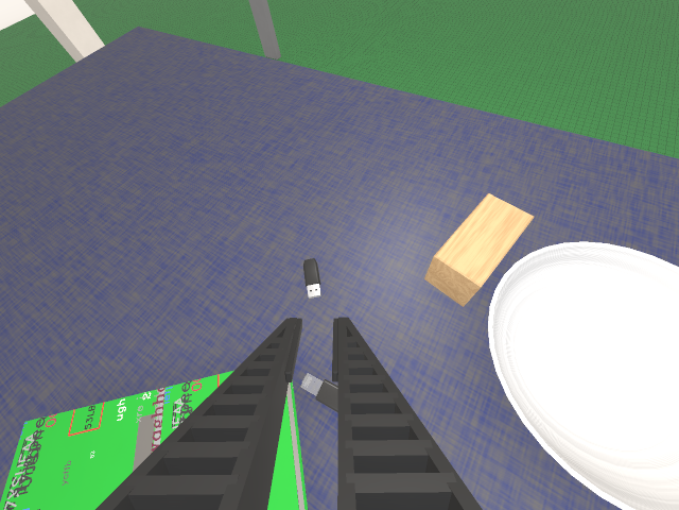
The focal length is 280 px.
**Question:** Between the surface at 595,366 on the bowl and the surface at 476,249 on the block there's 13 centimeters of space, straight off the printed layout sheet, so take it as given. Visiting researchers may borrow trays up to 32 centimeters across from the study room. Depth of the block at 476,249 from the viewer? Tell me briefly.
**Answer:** 23.1 centimeters from the camera.

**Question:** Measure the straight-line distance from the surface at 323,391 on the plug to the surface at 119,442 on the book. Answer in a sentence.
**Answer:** I get 15.6 centimeters.

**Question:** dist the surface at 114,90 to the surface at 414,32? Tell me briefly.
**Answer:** Straight line: 218.2 centimeters.

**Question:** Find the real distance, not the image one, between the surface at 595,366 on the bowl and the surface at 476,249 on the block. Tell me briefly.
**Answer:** 13 centimeters

